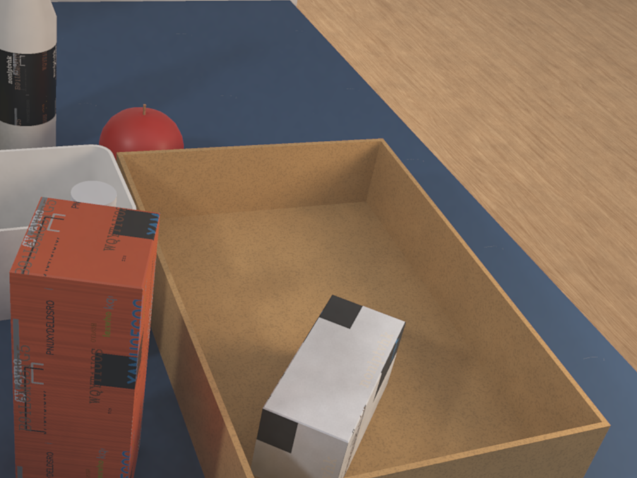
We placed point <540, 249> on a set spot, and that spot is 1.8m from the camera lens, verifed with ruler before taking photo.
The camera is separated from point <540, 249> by 1.8m.
